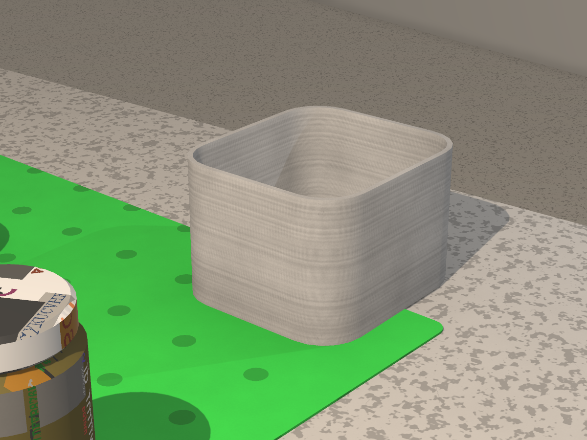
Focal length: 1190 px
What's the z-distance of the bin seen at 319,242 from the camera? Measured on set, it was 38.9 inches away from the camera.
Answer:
38.9 inches
